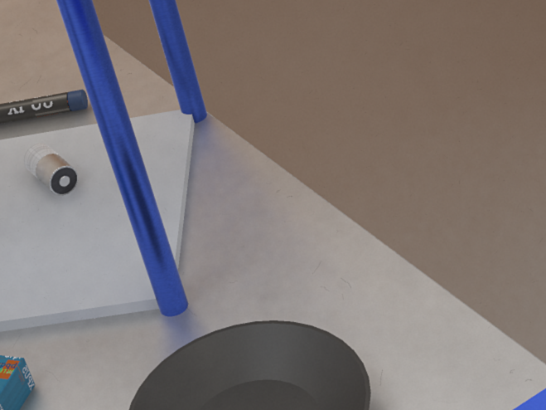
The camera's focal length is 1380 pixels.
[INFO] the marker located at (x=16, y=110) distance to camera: 123cm
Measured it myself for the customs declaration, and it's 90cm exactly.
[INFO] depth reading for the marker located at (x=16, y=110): 90cm
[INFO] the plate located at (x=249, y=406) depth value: 65cm
